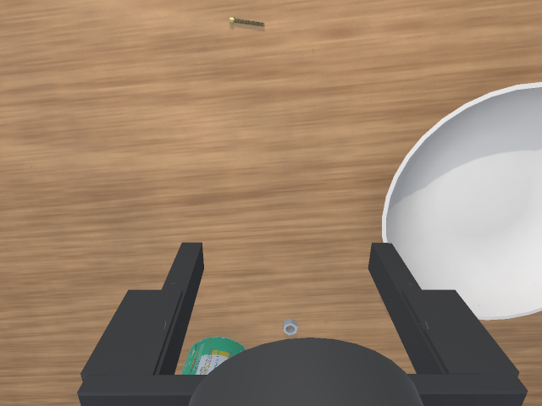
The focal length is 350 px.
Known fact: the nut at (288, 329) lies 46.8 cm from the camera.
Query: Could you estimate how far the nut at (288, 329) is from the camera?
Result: 46.8 cm
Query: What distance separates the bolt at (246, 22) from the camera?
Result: 33.6 cm
